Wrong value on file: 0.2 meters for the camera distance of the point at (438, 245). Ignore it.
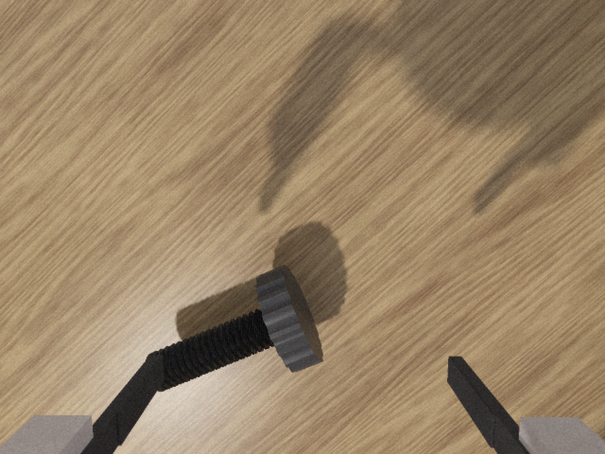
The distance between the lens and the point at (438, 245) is 0.22 meters.
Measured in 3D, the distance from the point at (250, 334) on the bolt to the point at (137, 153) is 0.11 meters.
